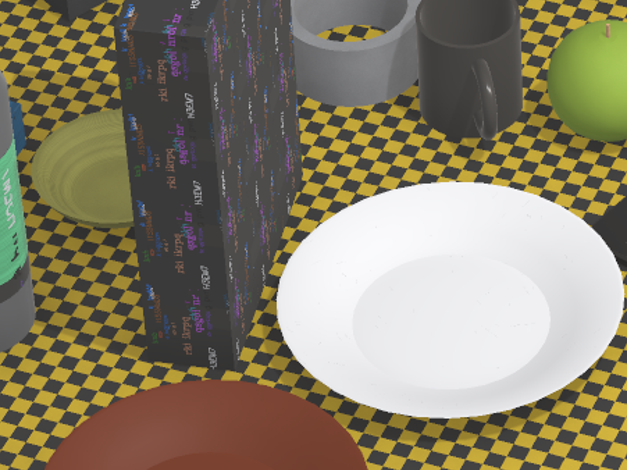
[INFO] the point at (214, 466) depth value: 2.86 m.
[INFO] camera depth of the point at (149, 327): 2.92 m.
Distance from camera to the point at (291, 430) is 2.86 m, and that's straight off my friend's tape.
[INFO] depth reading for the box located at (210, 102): 2.78 m.
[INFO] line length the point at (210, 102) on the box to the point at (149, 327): 0.2 m.
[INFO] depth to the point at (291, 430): 2.86 m.
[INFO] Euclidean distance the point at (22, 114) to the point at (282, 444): 0.37 m.
